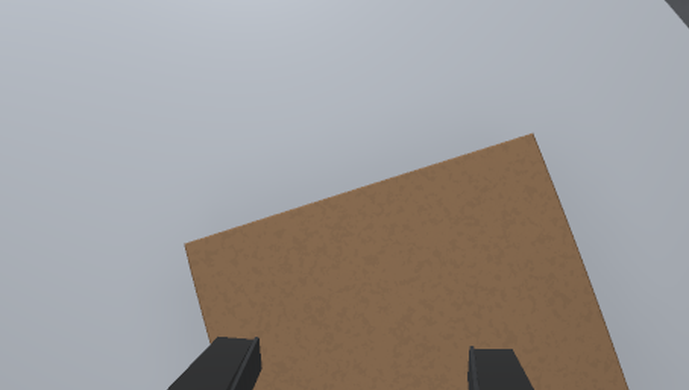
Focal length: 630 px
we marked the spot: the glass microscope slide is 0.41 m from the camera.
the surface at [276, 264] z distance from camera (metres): 0.22
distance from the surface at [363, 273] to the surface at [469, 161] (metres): 0.05
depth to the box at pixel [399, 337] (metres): 0.21
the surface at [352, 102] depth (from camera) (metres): 0.26
